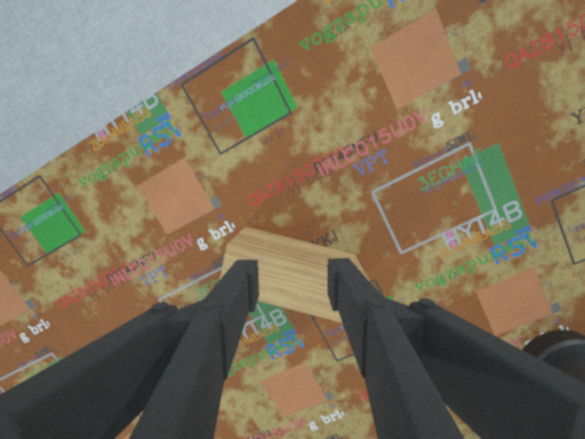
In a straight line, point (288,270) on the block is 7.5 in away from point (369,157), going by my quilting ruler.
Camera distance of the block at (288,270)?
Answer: approx. 11.3 in
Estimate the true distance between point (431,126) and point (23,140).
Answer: approx. 78.1 in
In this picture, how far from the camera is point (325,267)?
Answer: approx. 11.5 in
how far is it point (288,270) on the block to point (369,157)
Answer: 7.5 in
